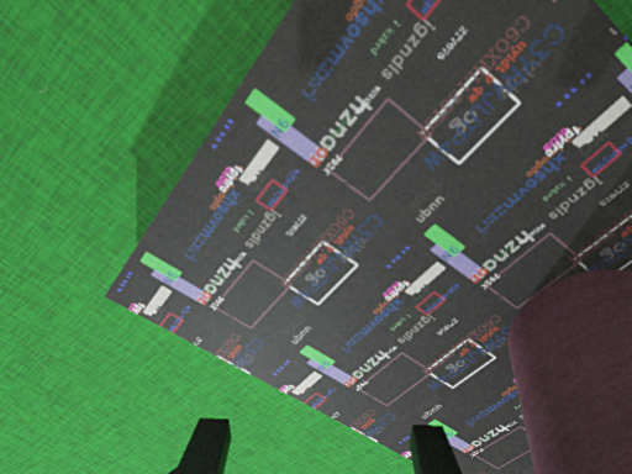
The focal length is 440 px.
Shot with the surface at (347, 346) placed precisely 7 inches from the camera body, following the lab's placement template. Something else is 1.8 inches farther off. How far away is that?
8.8 inches.
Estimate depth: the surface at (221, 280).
6.4 inches.
